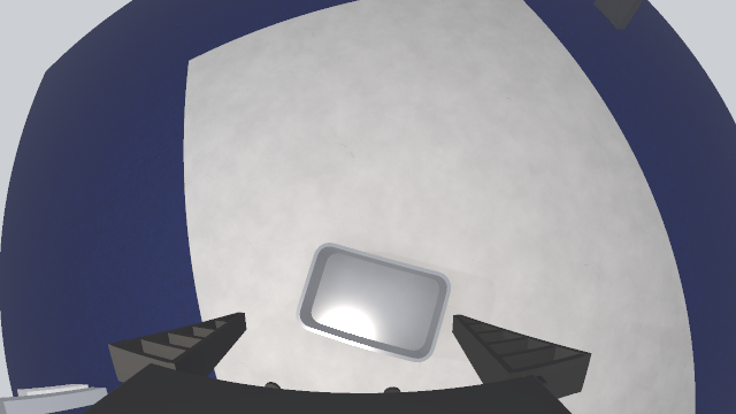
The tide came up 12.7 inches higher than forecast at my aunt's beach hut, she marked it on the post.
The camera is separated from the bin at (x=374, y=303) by 17.4 inches.
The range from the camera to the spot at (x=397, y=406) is 2.5 inches.
